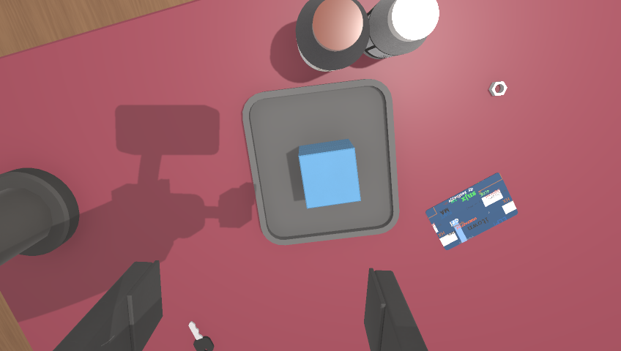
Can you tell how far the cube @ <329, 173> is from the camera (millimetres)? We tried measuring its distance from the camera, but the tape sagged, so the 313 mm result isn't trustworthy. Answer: 330 millimeters
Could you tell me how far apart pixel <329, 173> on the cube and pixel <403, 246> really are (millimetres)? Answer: 140 millimeters
